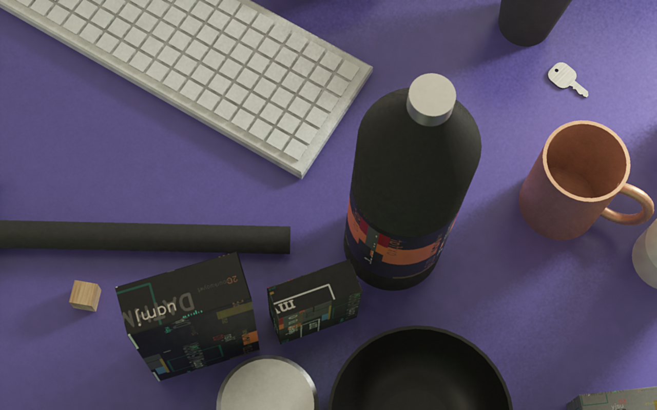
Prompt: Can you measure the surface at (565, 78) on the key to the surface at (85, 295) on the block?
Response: Approx. 493 mm

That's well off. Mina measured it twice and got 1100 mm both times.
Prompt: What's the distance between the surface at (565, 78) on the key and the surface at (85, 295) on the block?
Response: 1100 mm

